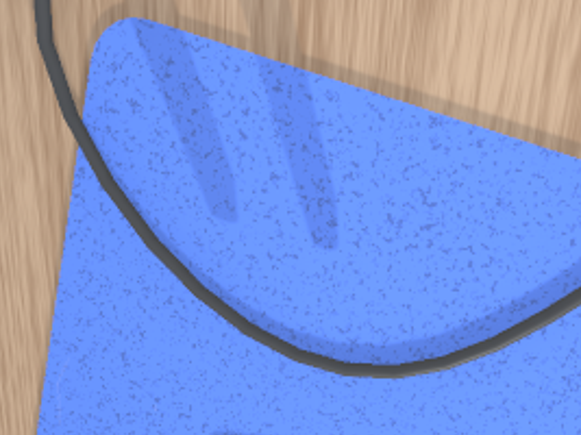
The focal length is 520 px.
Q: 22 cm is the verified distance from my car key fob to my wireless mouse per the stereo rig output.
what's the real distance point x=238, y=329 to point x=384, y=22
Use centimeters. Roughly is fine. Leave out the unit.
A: 10
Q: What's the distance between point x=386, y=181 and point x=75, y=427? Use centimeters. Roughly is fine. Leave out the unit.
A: 14
